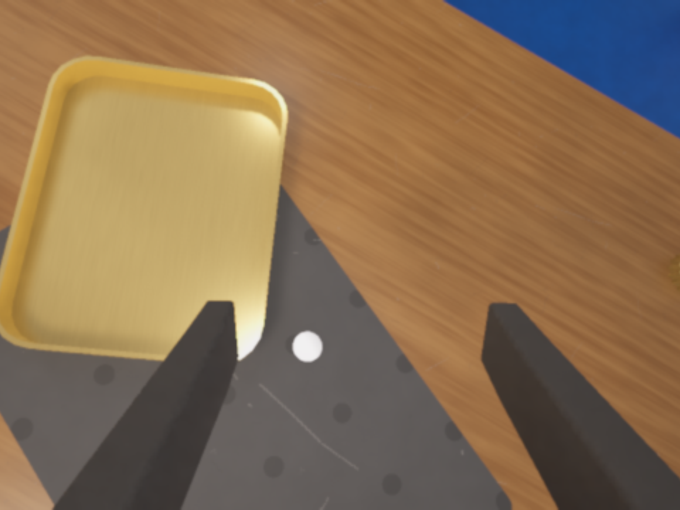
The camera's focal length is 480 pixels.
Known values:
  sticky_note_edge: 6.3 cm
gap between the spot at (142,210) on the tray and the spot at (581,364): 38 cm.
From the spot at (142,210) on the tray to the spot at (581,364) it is 38 cm.
